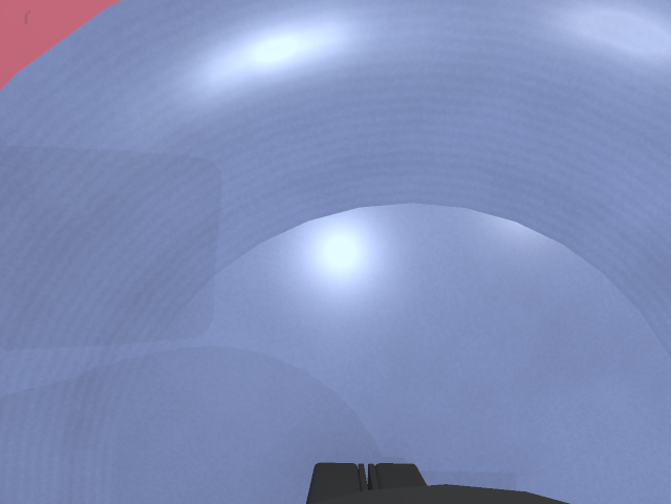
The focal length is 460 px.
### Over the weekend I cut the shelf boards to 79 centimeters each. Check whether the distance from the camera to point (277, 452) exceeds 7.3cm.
Yes

